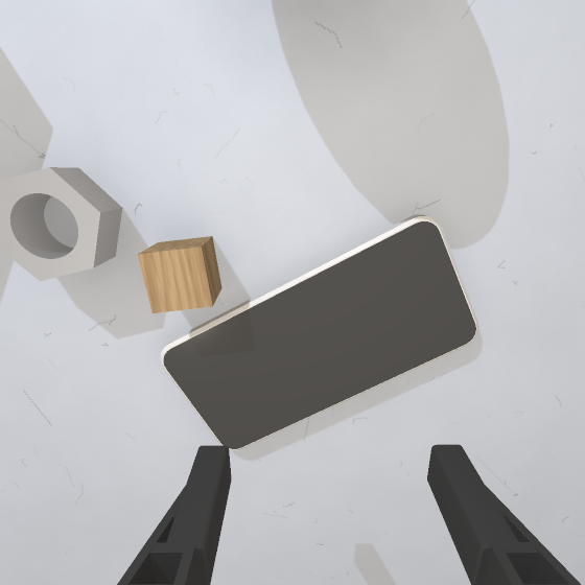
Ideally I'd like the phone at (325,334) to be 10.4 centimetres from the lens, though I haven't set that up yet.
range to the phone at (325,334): 16.7 centimetres
